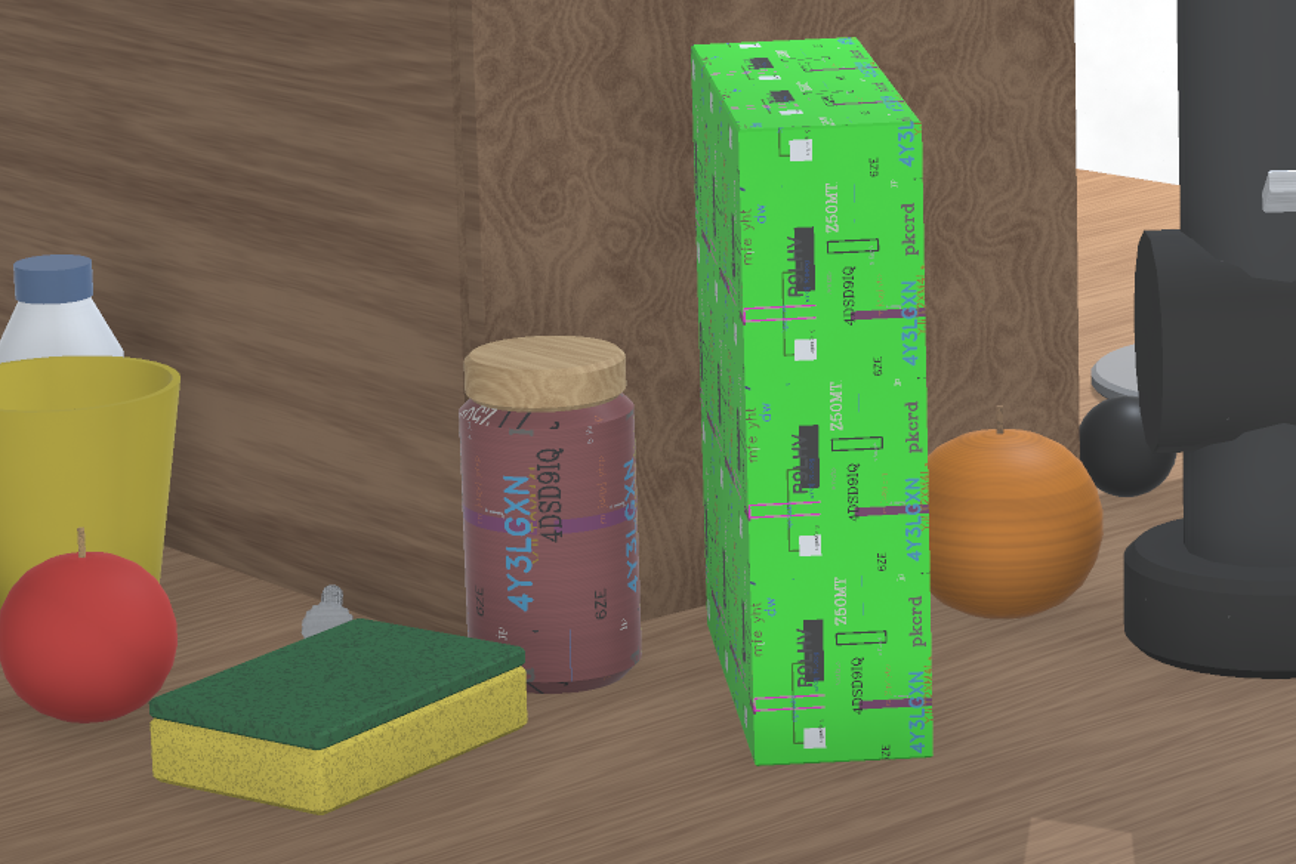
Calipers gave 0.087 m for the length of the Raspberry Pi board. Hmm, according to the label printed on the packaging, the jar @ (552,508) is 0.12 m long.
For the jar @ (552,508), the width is 0.06 m.
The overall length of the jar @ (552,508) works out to 0.12 m.
